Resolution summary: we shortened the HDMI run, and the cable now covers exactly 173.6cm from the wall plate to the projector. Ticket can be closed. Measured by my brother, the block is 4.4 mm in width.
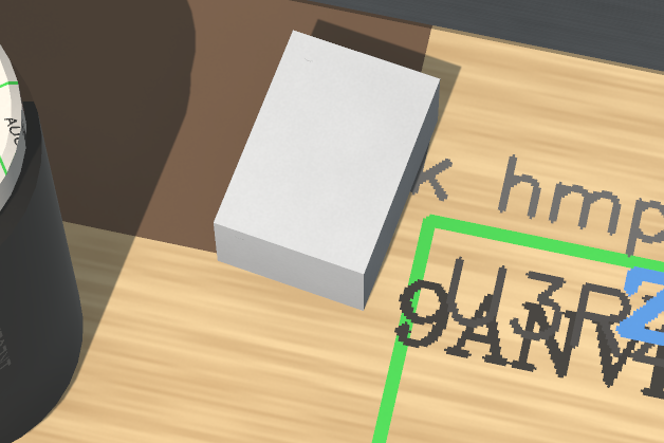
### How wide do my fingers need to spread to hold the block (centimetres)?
That 4.4 mm doesn't fit this picture. I'd estimate 4.4cm.

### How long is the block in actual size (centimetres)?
Approx. 6.2cm.

